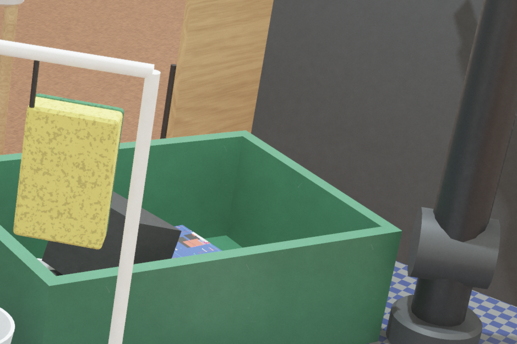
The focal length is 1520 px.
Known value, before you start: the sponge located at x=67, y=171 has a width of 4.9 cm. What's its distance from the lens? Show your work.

Real span ≈ 4.9 cm (your figure)
Endpoints: (21, 164), (114, 177)
Span in pixels = √((114 - 21)² + (177 - 164)²) = 94 px
Depth = focal length · real span / span in pixels = 1520 · 4.9 / 94 = 79.2 cm
